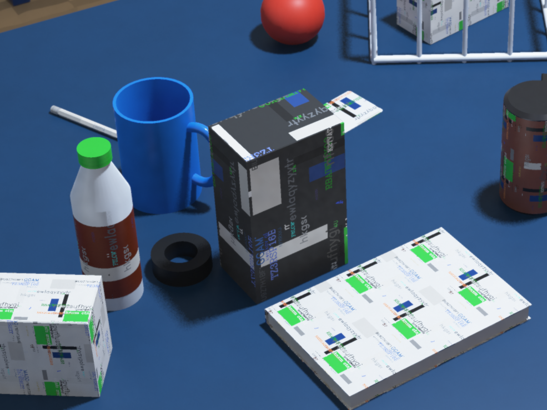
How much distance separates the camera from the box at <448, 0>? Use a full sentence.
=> The box at <448, 0> has a depth from the camera of 1.85 m.
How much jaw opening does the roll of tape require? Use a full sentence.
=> In reality, the roll of tape is 0.06 m wide.
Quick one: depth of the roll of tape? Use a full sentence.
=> The distance from the camera to the roll of tape is 1.54 m.
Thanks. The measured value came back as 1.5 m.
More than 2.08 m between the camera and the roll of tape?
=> no
